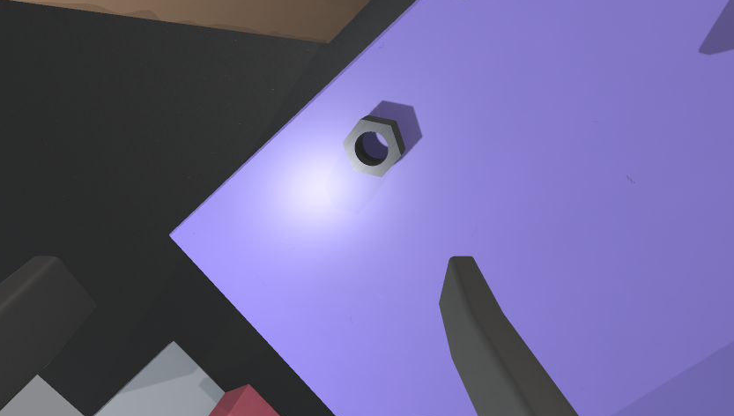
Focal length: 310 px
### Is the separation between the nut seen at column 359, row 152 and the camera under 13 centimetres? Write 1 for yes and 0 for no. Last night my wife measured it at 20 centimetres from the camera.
0

